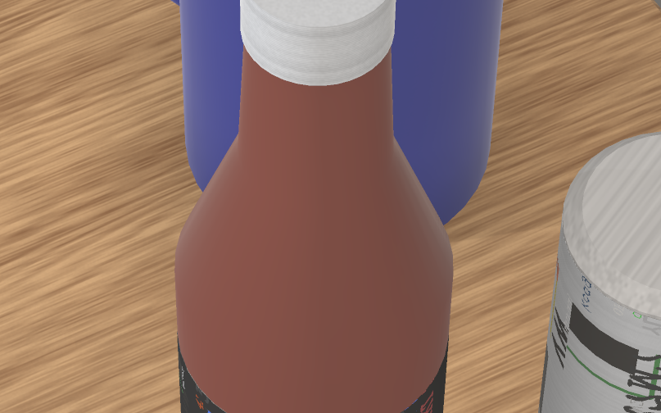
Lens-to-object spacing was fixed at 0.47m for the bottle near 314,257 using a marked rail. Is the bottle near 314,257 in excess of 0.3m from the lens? yes
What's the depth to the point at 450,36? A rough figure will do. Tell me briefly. Depth: 0.59m.
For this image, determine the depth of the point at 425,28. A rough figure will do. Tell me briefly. The depth is 0.58m.
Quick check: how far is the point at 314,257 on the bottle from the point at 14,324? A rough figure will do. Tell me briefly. Straight line: 0.17m.
